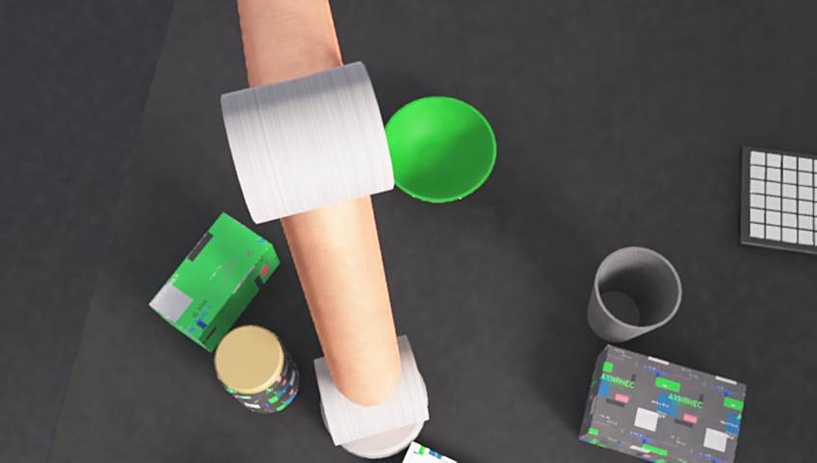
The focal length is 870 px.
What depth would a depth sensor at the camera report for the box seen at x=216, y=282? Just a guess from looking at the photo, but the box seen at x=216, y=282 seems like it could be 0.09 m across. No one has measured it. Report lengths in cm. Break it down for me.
Real size ≈ 8.7 cm
Opposite edges: (187, 258), (247, 304)
Size in the image = √((247 − 187)² + (304 − 258)²) = 76 px
Distance = focal length × real size ÷ size in the image = 870 × 8.7 ÷ 76 = 99.6 cm
